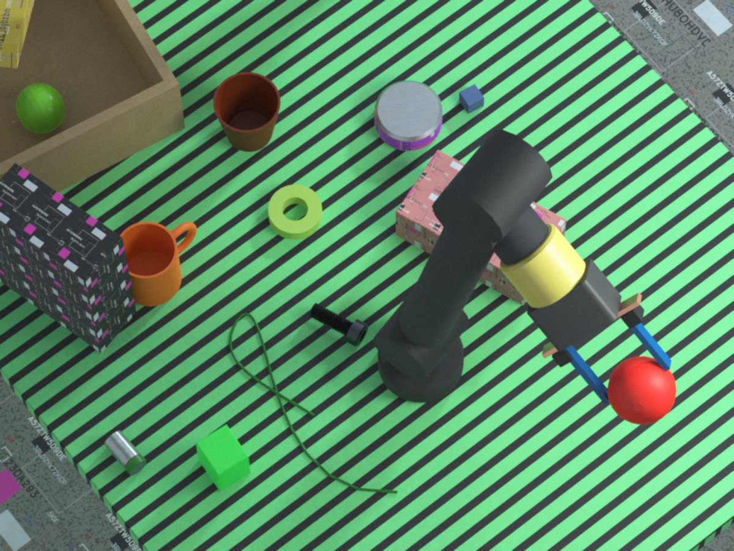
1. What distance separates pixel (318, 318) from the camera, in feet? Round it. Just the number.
13
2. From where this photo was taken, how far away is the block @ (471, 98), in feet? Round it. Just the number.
13
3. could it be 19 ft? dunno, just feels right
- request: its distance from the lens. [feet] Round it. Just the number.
13
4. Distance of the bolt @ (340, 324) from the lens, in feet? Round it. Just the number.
13
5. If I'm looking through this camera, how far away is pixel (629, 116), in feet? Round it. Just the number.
13
